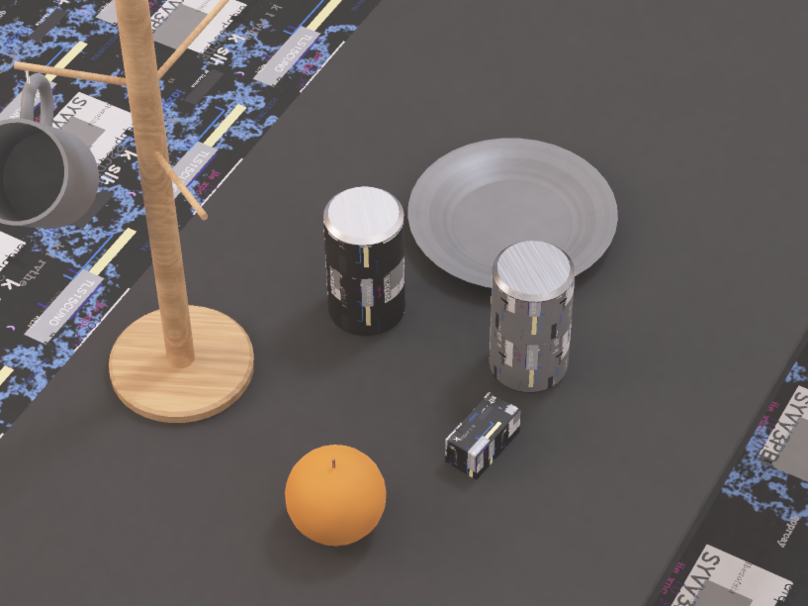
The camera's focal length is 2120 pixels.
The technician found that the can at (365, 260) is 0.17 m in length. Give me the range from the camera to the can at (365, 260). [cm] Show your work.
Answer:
Actual size ≈ 17.0 cm (from the question)
Edges: (363, 187), (365, 336)
Apparent size = √((365 - 363)² + (336 - 187)²) = 149 px
Depth = focal length · actual size / apparent size = 2120 · 17.0 / 149 = 241.9 cm
